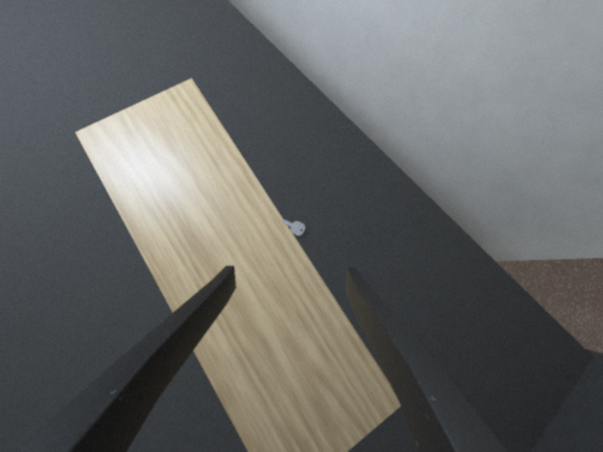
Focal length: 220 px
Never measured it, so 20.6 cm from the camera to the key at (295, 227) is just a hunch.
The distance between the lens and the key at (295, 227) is 38.4 cm.
